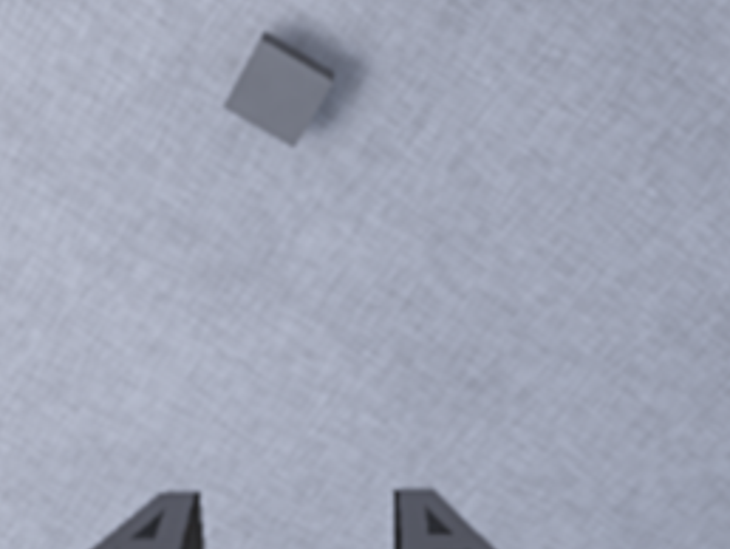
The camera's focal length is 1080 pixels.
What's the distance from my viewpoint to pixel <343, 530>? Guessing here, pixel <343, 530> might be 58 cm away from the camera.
Roughly 48.5 cm.

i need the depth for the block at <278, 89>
Roughly 39.2 cm.

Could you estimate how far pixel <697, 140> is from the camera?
Roughly 41.4 cm.

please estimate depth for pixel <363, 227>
Roughly 42.9 cm.

